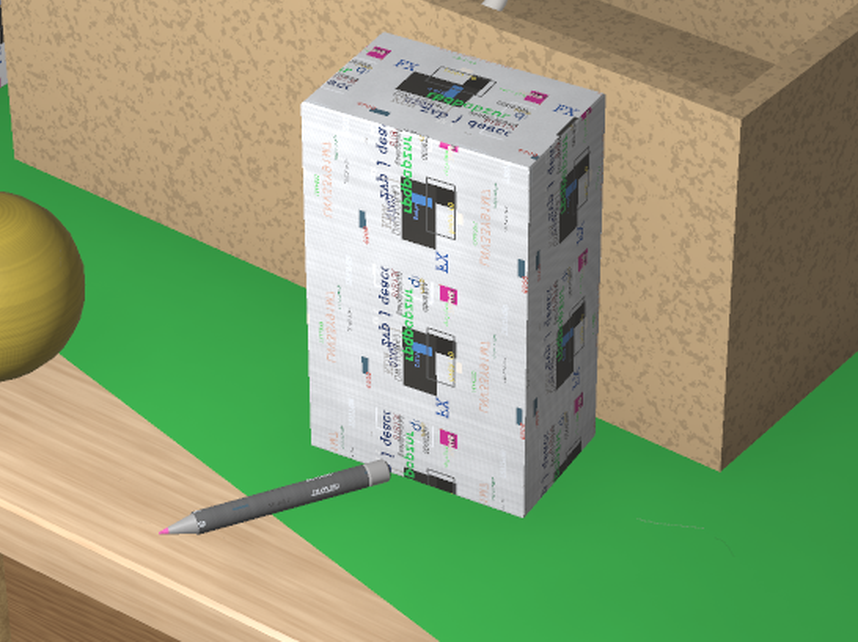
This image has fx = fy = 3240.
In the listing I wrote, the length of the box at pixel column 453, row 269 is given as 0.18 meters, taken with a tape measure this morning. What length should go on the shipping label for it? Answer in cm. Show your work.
Physical size ≈ 18.0 cm (your figure)
So the length is 18.0 cm.
